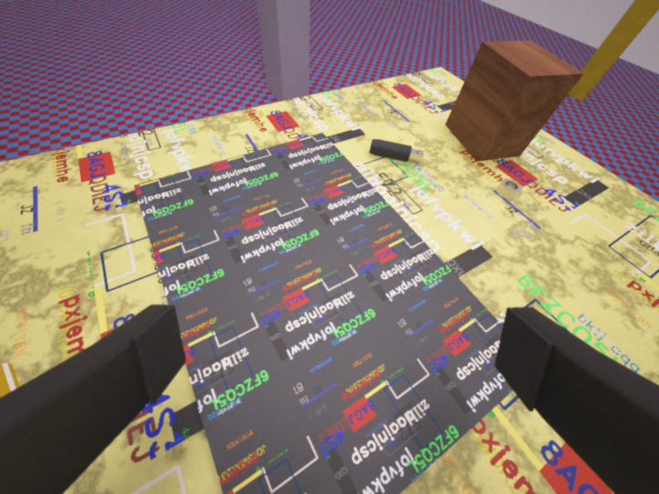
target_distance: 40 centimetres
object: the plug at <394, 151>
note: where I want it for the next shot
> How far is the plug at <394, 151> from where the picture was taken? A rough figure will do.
24 centimetres.
